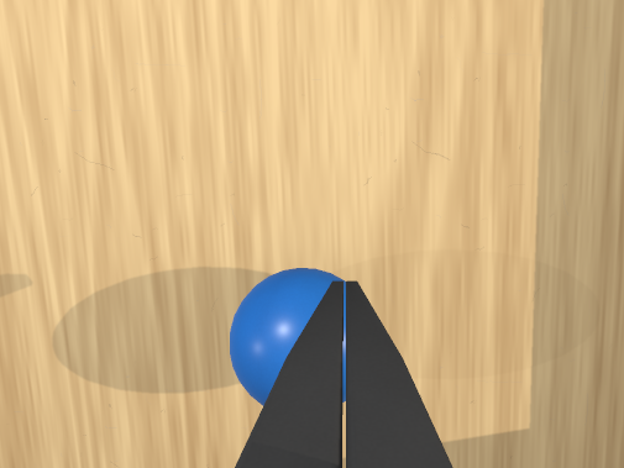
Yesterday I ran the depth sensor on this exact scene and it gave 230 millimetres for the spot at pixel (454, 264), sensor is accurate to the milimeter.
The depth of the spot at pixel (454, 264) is 230 millimetres.
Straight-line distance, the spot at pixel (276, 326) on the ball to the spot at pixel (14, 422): 183 millimetres.
